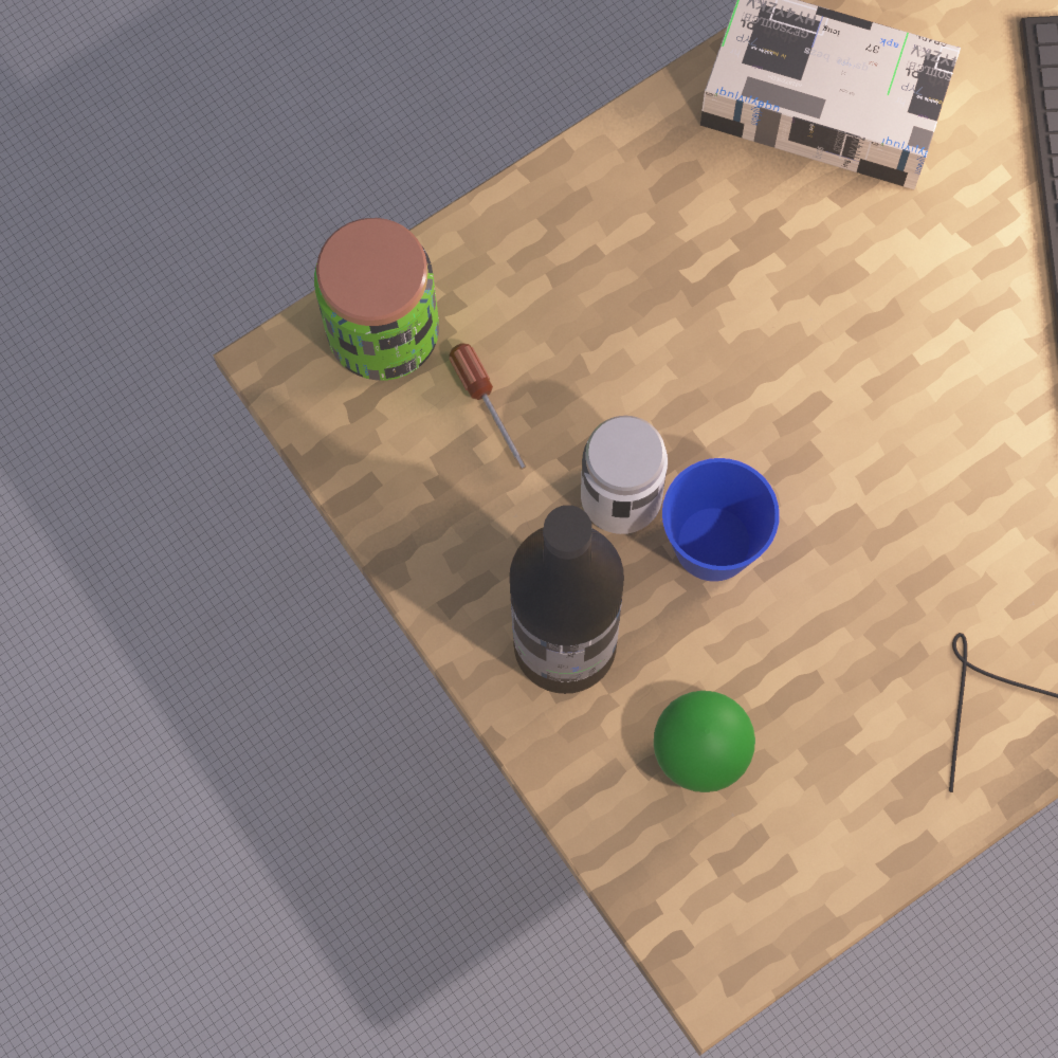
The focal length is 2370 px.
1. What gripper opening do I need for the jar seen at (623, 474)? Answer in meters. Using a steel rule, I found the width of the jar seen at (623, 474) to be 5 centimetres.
0.05
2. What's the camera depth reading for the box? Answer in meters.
1.52
